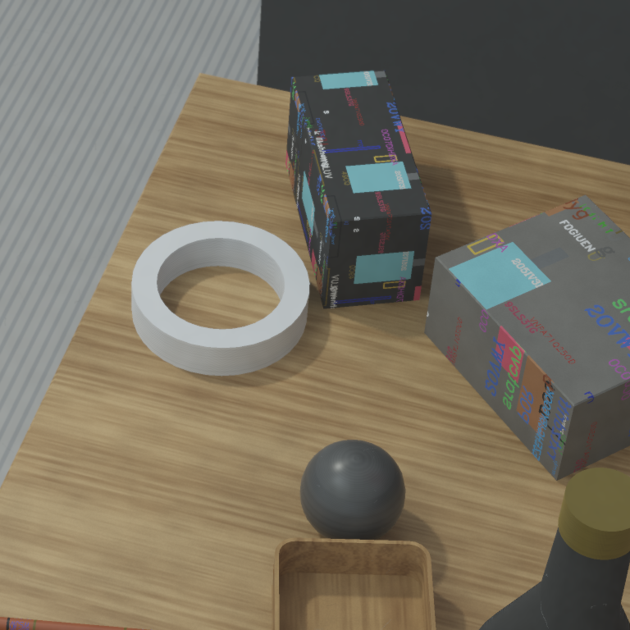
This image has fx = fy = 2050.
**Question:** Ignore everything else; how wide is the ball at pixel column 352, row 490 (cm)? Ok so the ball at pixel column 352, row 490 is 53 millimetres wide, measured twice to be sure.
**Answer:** 5.3 cm

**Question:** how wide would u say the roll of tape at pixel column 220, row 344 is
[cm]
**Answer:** about 9.9 cm

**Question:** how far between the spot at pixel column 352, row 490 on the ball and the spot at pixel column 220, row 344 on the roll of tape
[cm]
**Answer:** about 14.2 cm

